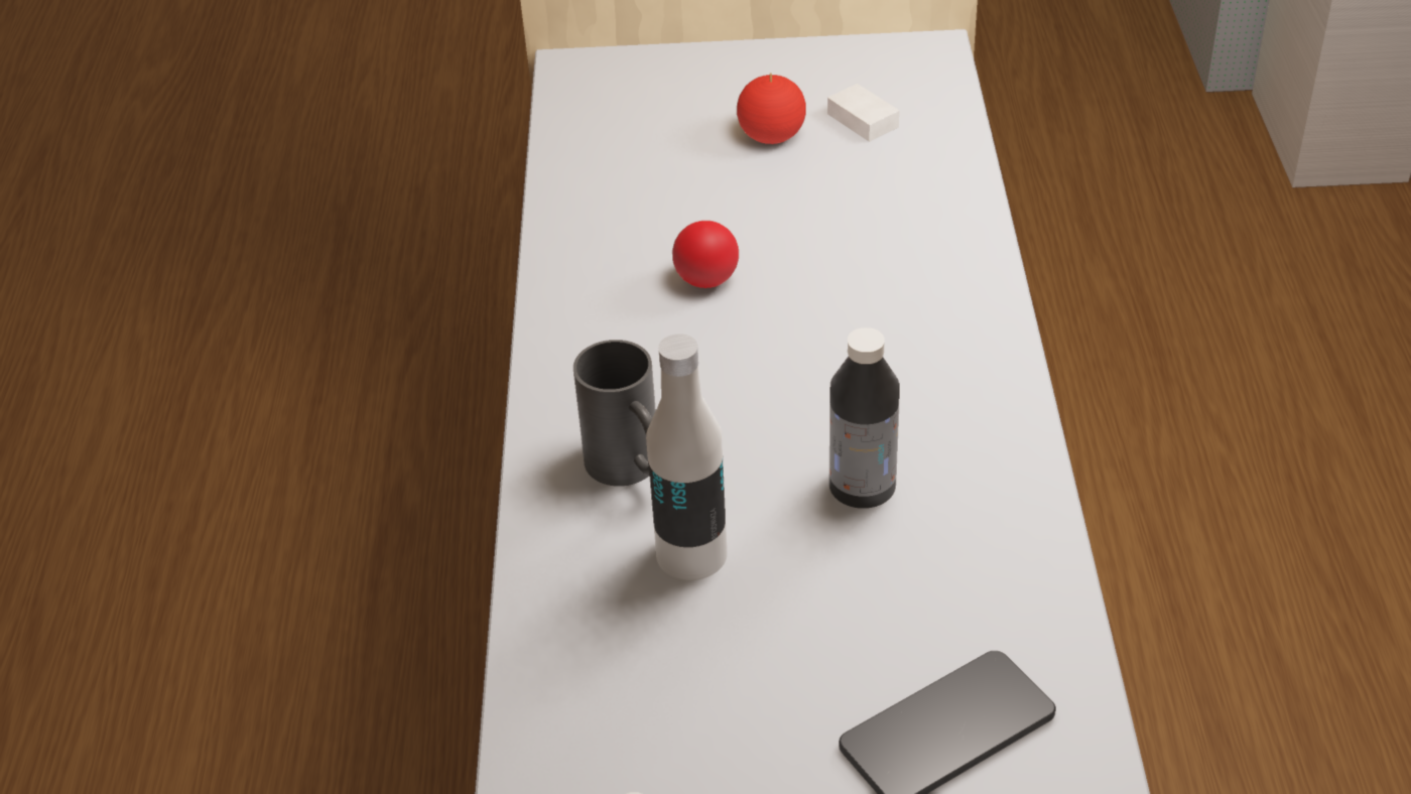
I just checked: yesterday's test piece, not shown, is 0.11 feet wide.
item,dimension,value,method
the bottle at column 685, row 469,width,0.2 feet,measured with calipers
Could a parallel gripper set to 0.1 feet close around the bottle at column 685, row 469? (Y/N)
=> N
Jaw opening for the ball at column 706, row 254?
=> around 0.2 feet
